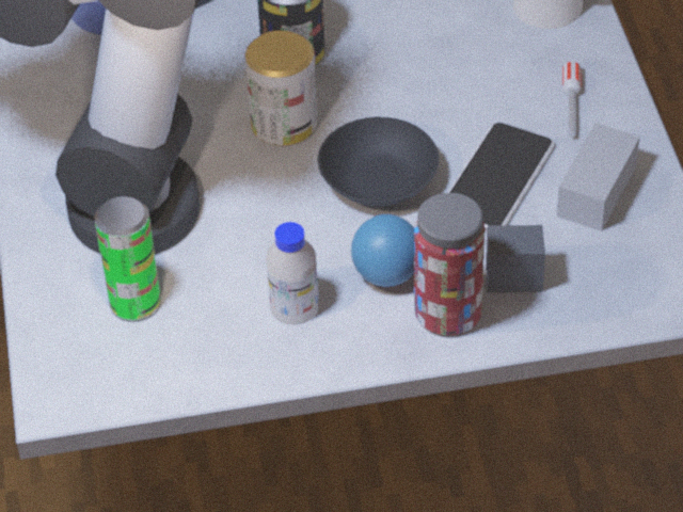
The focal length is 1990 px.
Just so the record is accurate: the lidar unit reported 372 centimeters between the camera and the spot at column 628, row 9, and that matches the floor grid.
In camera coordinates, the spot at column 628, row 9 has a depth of 372 centimeters.
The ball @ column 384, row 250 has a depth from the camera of 199 centimeters.
